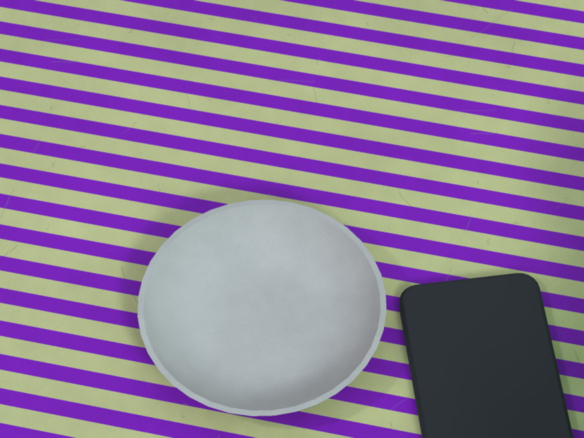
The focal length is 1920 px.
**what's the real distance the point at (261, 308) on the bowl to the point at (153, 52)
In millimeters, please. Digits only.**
182

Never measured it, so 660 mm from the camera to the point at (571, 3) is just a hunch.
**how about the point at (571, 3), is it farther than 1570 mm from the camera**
No

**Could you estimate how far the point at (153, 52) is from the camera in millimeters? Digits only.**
1097

